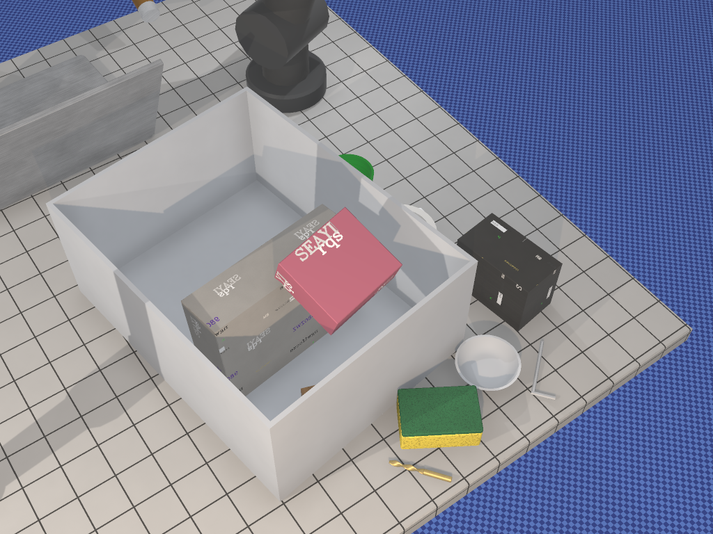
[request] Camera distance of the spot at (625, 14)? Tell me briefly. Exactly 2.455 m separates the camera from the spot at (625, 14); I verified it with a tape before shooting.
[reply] According to the information above, 2.455 m.
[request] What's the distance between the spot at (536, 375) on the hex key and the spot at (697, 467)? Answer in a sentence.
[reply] I get 0.798 m.
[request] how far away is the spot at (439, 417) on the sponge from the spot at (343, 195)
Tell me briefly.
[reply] Straight line: 0.275 m.
